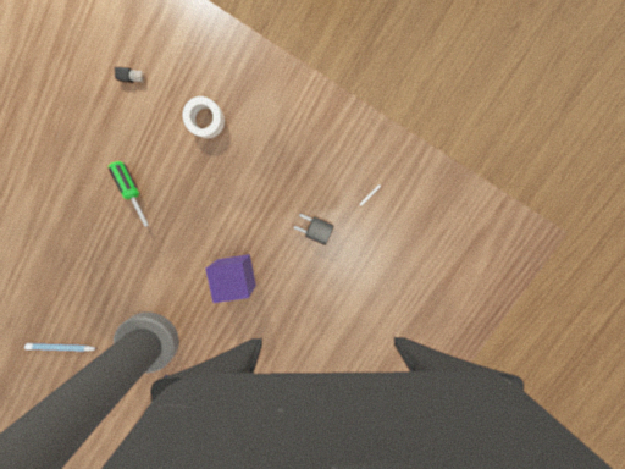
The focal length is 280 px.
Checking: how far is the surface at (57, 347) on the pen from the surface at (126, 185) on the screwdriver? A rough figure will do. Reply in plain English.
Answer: Straight-line distance, the surface at (57, 347) on the pen to the surface at (126, 185) on the screwdriver: 0.28 m.
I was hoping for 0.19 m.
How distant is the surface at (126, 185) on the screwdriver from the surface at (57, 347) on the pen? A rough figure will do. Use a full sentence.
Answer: In the real scene, the surface at (57, 347) on the pen and the surface at (126, 185) on the screwdriver are separated by 0.28 m, point to point.
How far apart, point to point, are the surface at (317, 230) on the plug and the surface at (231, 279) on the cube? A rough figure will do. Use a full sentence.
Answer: The 3D distance between the surface at (317, 230) on the plug and the surface at (231, 279) on the cube comes to 0.13 m.
